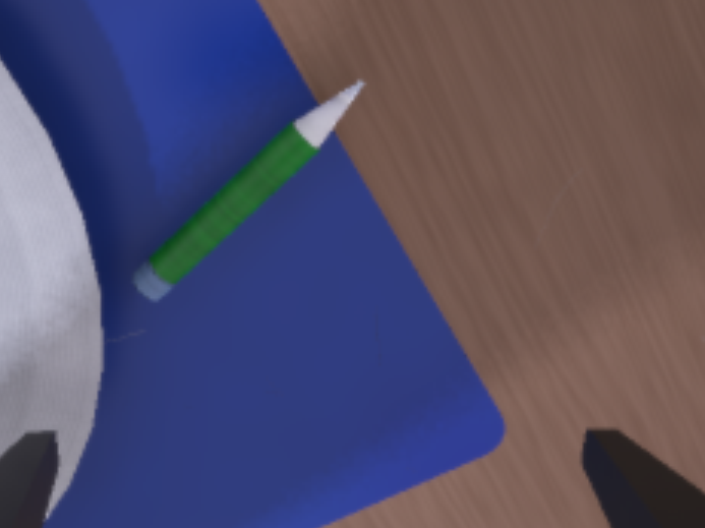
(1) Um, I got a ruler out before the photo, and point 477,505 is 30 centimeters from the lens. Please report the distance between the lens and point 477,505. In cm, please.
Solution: 30 centimeters
